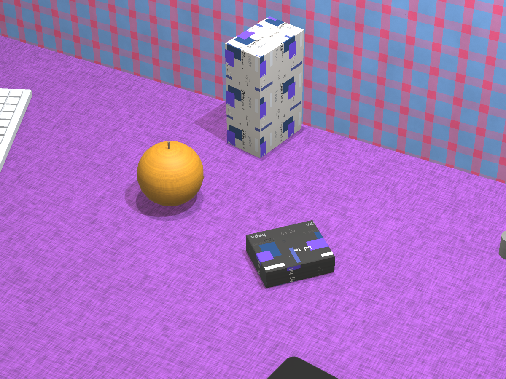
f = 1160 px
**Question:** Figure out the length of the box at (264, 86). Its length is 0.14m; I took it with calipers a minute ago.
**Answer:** 0.14m

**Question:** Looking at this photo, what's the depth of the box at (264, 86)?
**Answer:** 1.14m

